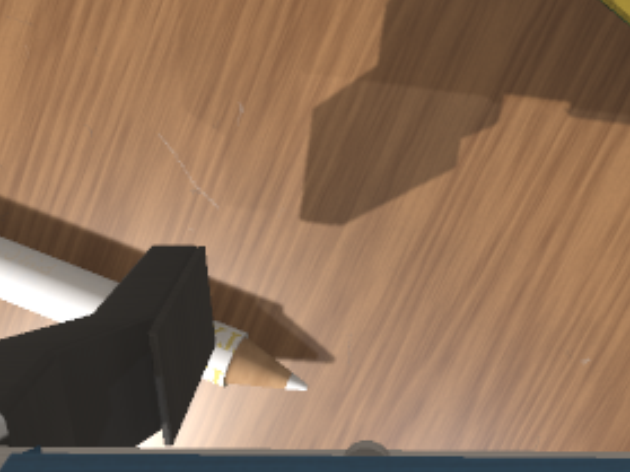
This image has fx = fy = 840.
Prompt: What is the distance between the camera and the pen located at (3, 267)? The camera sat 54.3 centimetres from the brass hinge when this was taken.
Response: 16.9 centimetres

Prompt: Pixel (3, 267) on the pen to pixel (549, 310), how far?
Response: 10.2 centimetres

